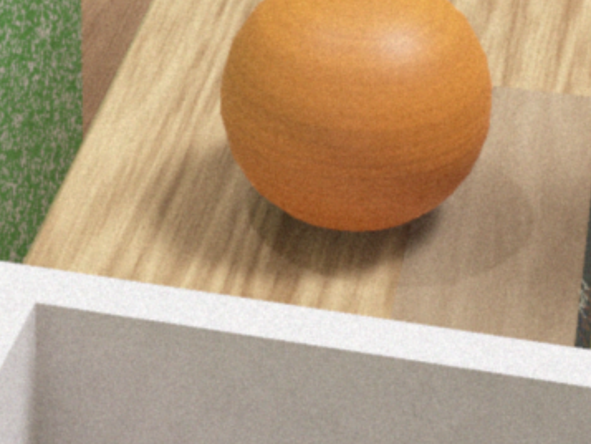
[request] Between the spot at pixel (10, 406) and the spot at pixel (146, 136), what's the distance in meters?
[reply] 0.3 meters.
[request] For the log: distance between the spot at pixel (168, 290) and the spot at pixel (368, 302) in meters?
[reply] 0.214 meters.
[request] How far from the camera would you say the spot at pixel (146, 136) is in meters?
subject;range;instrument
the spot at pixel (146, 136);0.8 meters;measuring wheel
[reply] 0.8 meters.
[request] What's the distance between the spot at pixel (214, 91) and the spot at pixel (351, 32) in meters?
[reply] 0.117 meters.
